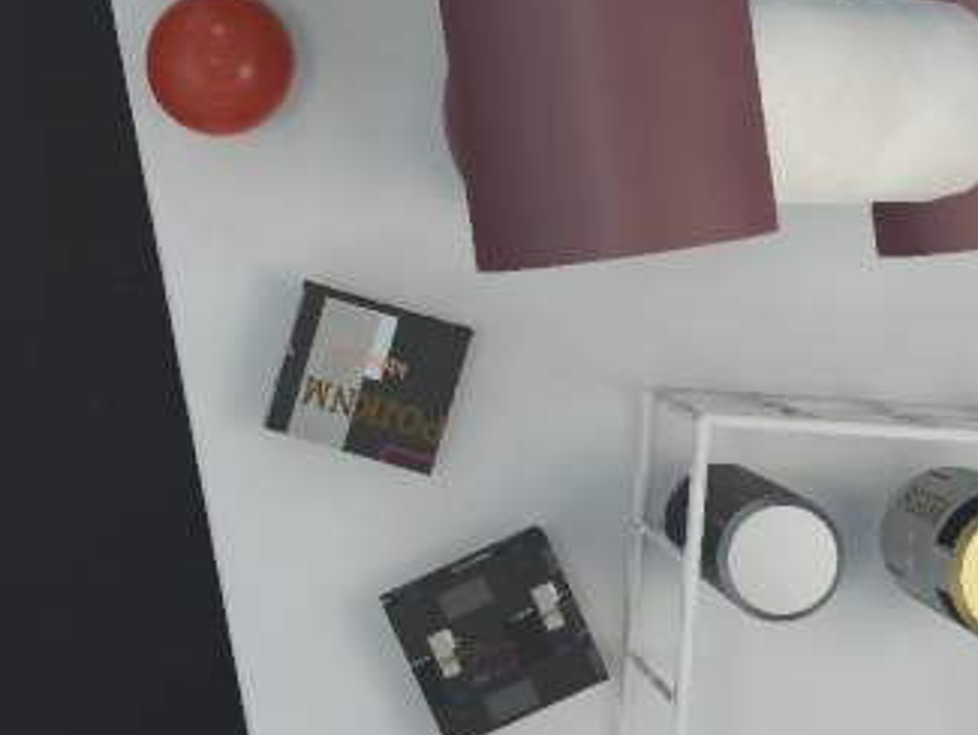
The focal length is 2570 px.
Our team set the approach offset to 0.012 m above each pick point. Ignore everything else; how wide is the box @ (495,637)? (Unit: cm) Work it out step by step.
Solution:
Depth ~ 116.2 cm
Edge pixels: (413, 674), (572, 601)
Span in pixels = sqrt((572 - 413)**2 + (674 - 601)**2) = 175 px
Actual span = depth * span in pixels / focal length = 116.2 * 175 / 2570 = 7.9 cm
